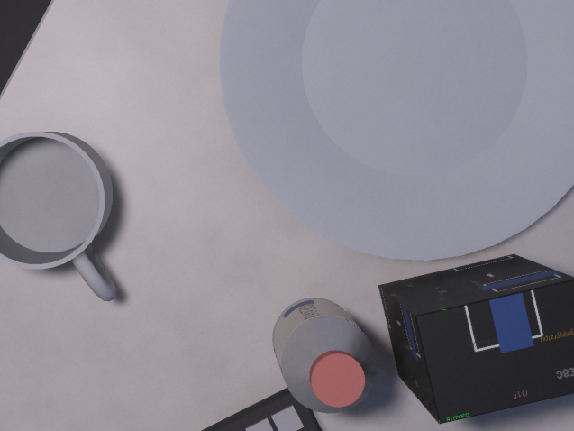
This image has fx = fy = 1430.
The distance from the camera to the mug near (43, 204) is 94.2 centimetres.
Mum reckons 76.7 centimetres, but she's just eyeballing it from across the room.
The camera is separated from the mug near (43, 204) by 94.2 centimetres.
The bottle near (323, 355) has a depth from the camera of 81 centimetres.
